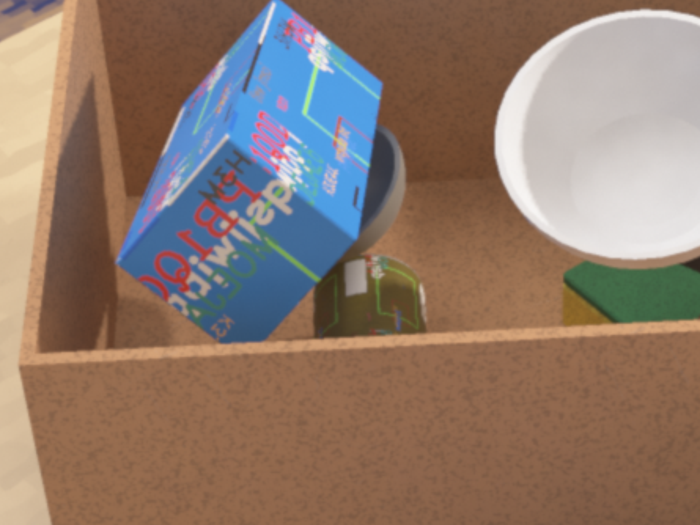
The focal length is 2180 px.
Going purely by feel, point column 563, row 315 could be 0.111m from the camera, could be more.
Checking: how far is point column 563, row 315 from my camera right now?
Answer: approximately 1.054m
